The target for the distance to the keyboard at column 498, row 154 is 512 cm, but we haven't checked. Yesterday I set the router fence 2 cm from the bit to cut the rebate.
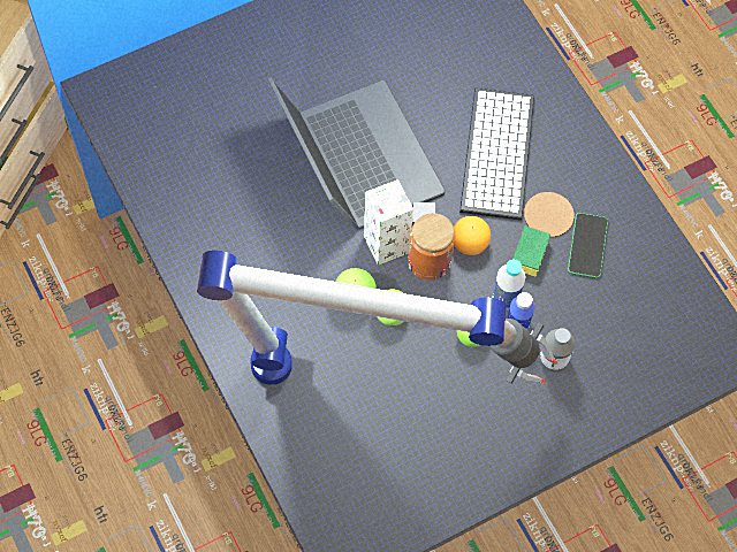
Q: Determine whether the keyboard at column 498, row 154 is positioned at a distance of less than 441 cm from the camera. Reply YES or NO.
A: YES.
